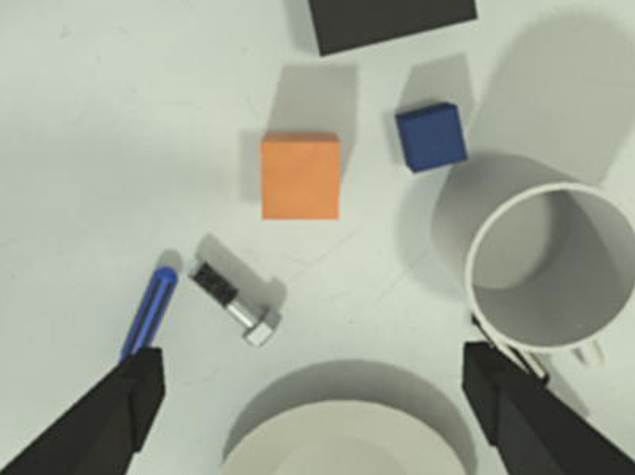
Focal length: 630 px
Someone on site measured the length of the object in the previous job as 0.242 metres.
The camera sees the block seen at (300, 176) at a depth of 0.339 metres.
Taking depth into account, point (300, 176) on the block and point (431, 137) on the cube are 0.075 metres apart.
